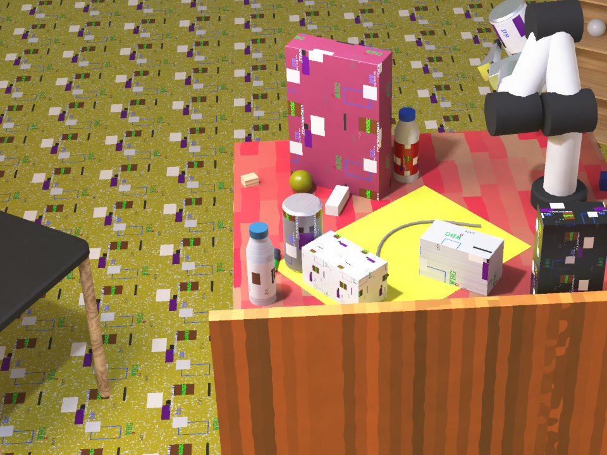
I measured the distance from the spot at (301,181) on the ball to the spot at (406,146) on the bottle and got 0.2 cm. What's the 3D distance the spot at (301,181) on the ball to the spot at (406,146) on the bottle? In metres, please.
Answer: That 0.2 cm doesn't fit this picture. I'd estimate 0.2 m.
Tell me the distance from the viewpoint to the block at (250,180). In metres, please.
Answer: It's about 2.33 m away.
